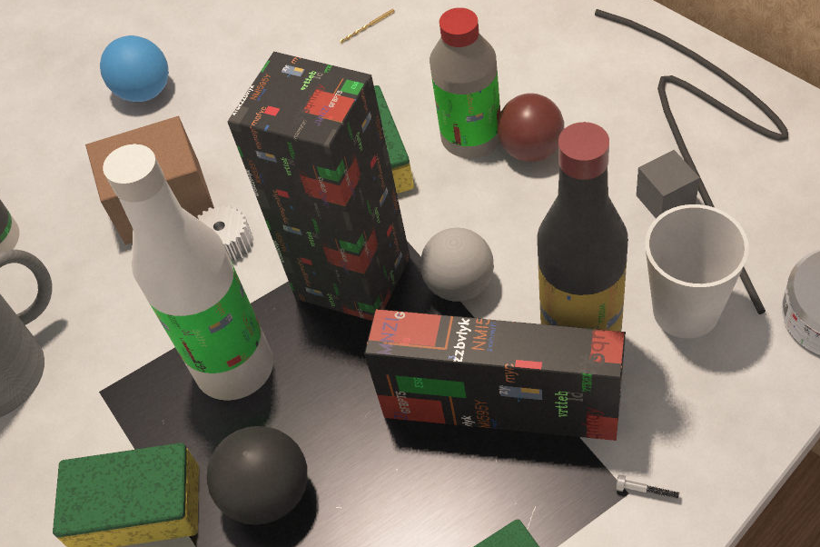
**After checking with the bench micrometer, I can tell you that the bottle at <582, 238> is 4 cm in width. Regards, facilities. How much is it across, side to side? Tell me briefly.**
Based on your figure, 4 cm.

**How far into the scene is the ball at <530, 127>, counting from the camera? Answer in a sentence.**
It's 65.4 cm away.

